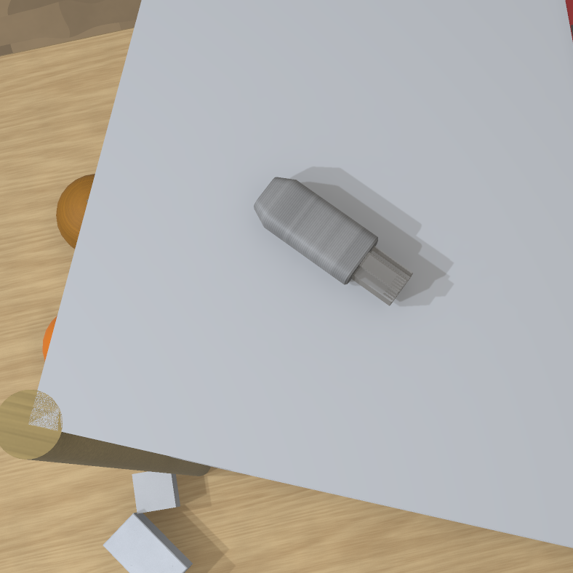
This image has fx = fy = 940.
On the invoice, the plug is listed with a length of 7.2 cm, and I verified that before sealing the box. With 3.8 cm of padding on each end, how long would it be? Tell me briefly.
That would be 14.8 cm.
